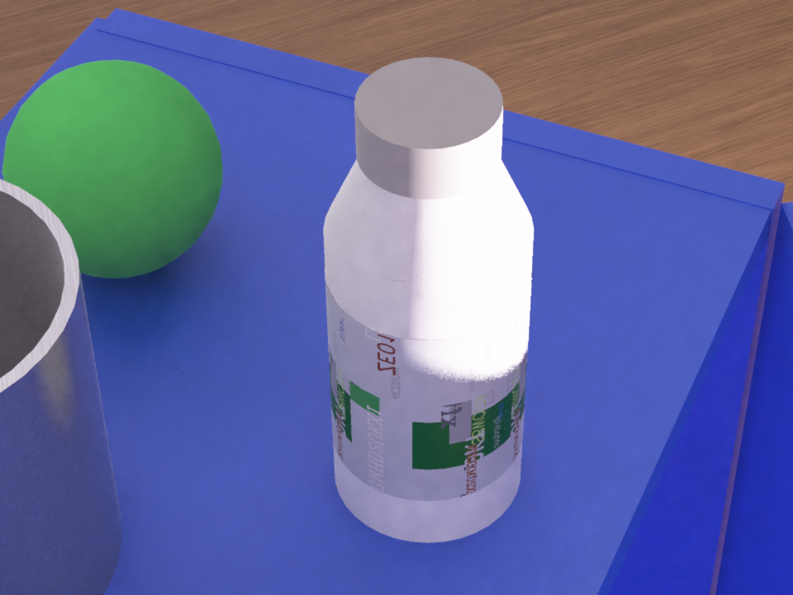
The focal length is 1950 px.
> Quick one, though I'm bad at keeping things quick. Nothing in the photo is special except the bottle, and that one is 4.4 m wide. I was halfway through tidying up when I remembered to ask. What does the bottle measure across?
That 4.4 m doesn't fit this picture. I'd estimate 4.4 cm.
